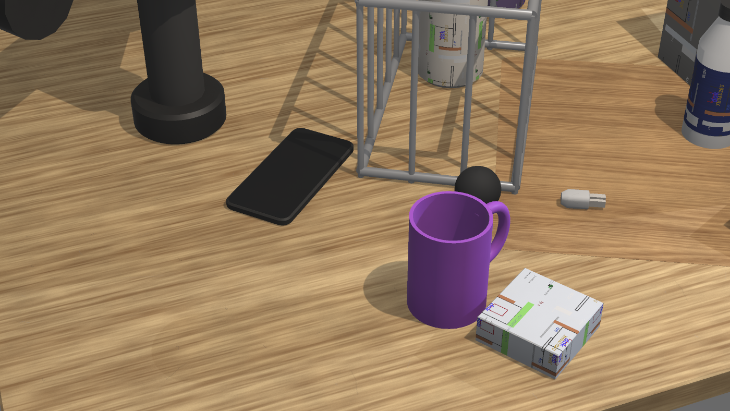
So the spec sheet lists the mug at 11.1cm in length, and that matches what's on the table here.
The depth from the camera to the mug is 89.6cm.
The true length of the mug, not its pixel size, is 11.1cm.
